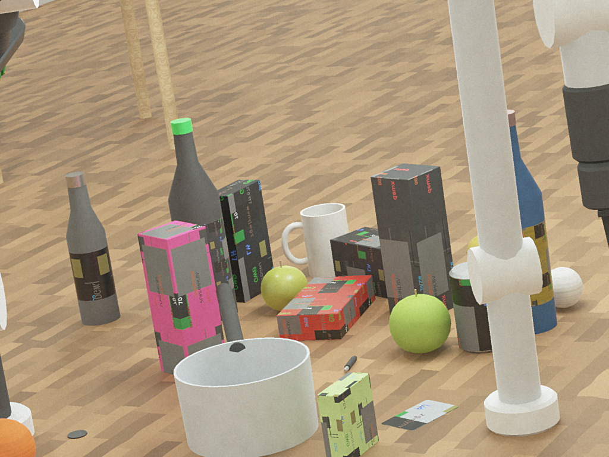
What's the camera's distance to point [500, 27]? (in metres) Approx. 4.89 metres
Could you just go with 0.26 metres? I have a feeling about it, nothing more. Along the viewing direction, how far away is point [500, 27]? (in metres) Approx. 4.89 metres
